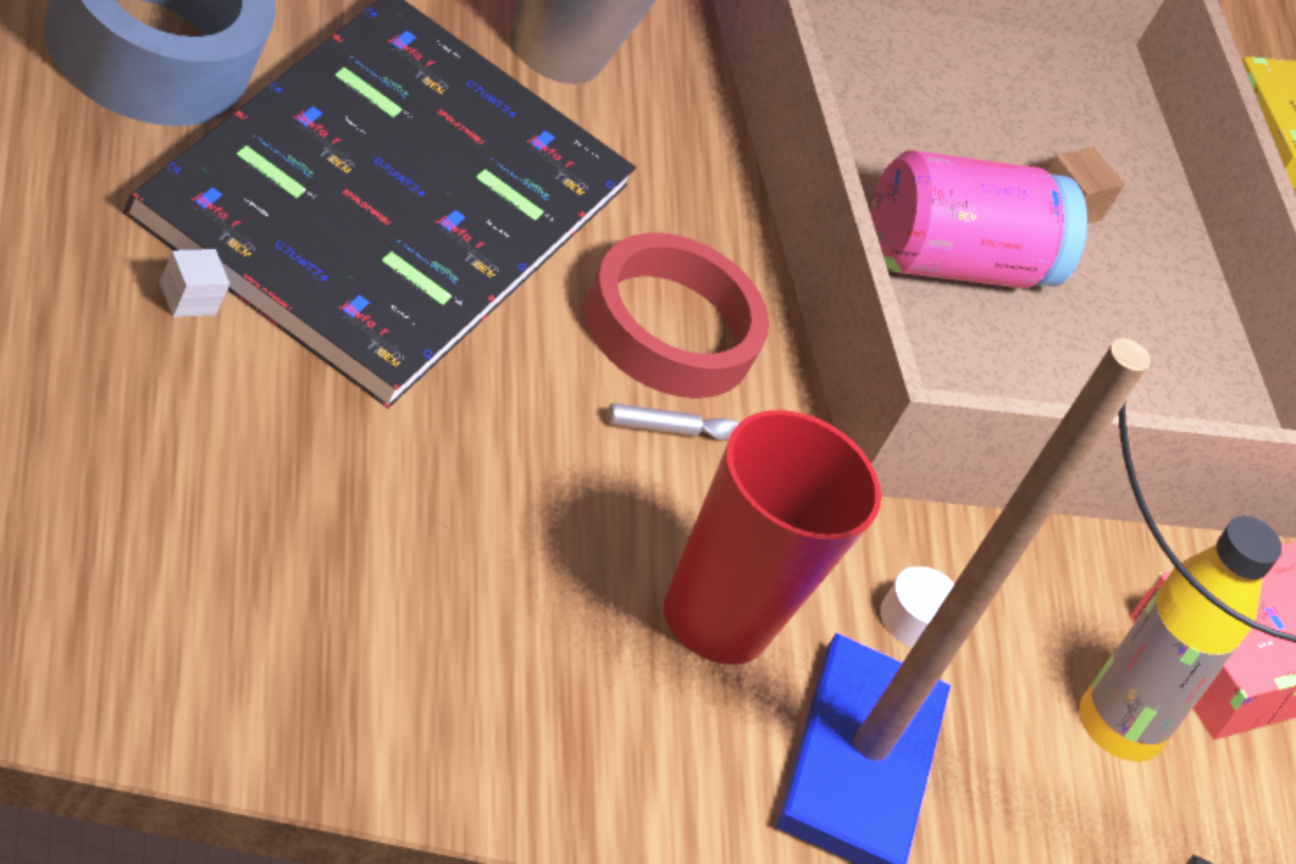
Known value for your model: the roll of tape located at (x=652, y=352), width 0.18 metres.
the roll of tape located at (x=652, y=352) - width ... 0.18 metres.
